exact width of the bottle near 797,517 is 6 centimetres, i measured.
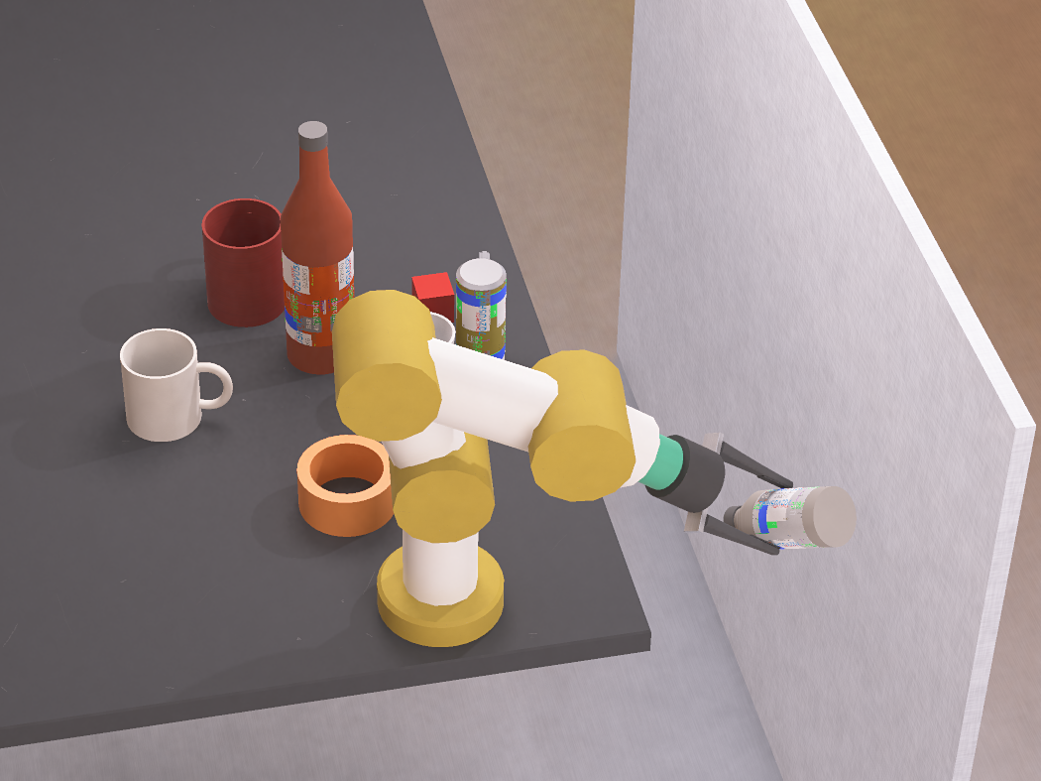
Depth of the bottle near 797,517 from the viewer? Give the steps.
True size ≈ 6.0 cm (from the question)
Edges: (788, 488), (790, 548)
Size in the image = √((790 − 788)² + (548 − 488)²) = 60 px
Focal length ≈ 2810 px
Distance from the camera = focal length × true size ÷ size in the image = 2810 × 6.0 ÷ 60 = 281.0 cm
